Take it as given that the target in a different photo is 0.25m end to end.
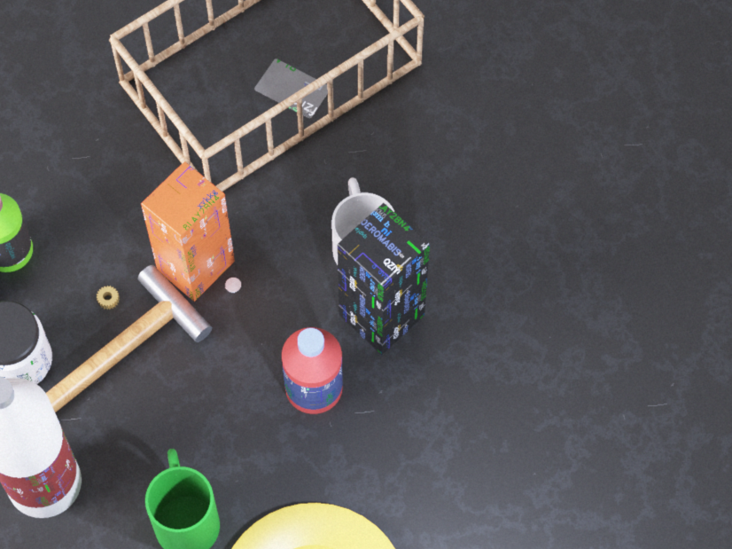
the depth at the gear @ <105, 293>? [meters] 2.33m
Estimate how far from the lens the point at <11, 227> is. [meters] 2.27m
